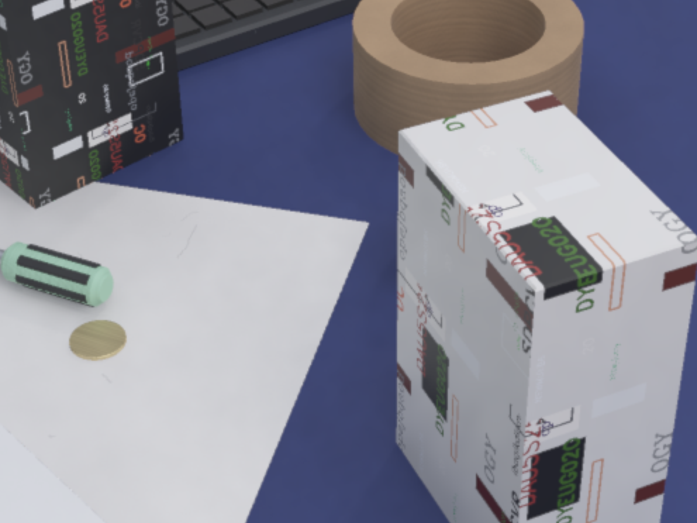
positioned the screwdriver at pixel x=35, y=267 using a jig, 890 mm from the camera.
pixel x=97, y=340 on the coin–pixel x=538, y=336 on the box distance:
315 mm
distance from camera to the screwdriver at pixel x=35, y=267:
890 mm
